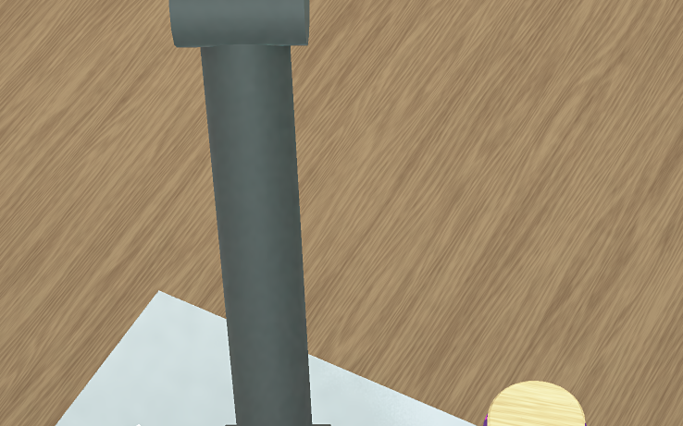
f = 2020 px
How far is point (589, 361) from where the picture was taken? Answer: Approximately 2.91 m.
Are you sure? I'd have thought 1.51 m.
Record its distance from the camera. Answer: Approximately 2.91 m.
